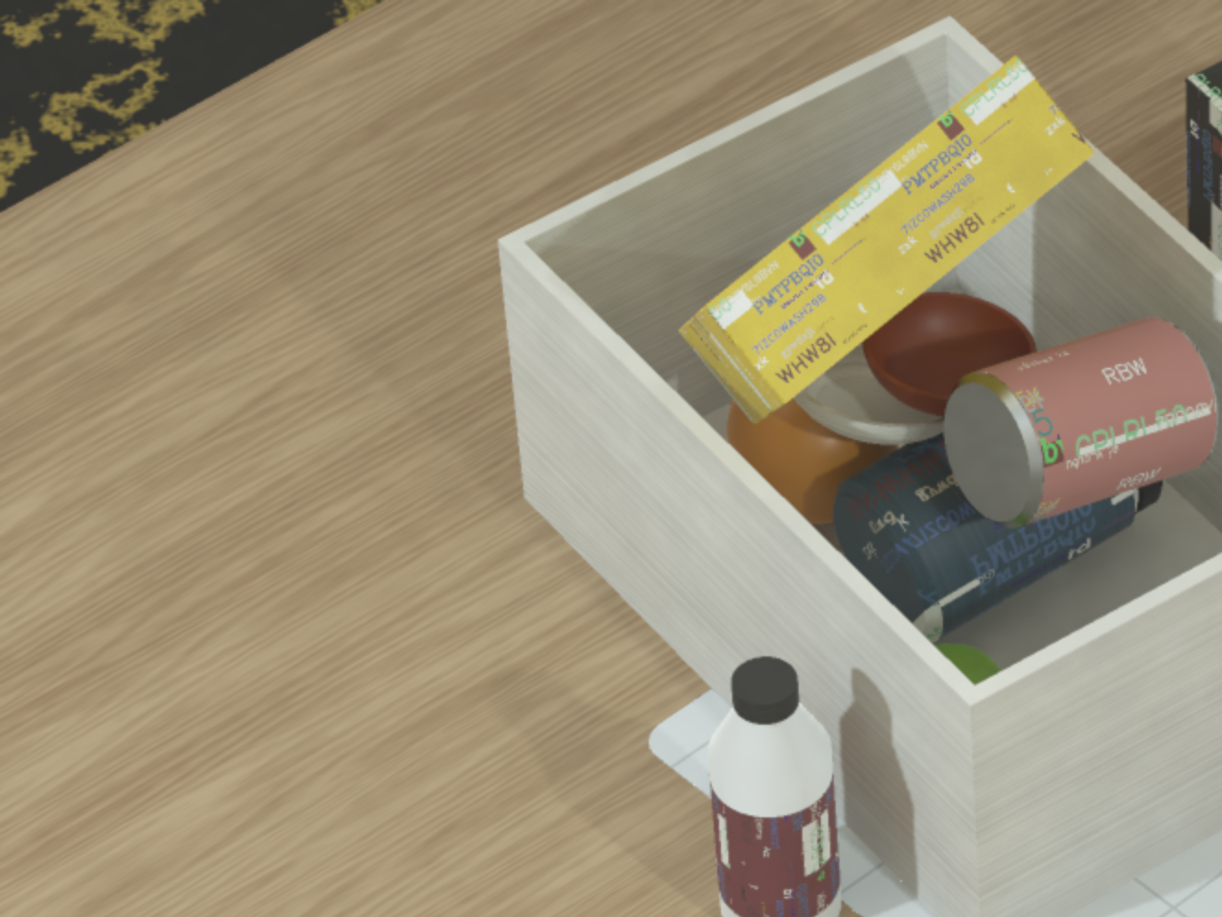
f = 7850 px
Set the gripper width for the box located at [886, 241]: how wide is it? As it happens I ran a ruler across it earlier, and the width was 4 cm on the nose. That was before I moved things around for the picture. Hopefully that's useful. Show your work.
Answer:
Physical size = 4.0 cm, as given
There's nothing to calculate: the width is 4.0 cm.
